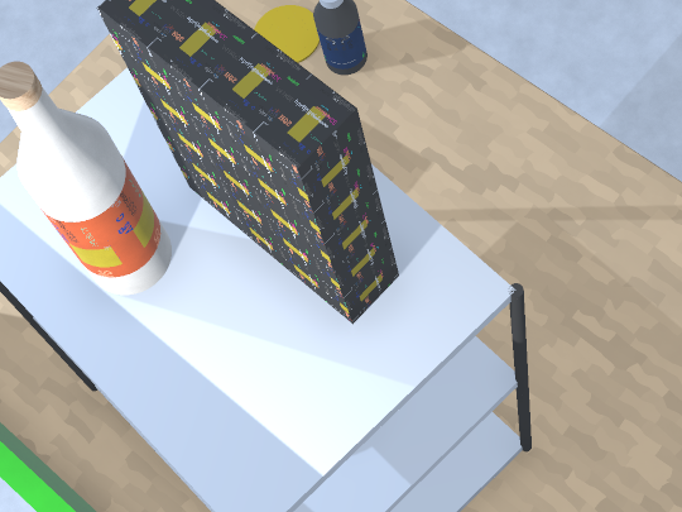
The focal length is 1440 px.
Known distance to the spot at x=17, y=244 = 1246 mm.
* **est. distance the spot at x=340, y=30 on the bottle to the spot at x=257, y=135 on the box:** 794 mm.
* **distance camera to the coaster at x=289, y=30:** 1827 mm.
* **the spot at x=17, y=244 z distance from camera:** 1246 mm.
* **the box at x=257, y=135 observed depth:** 934 mm.
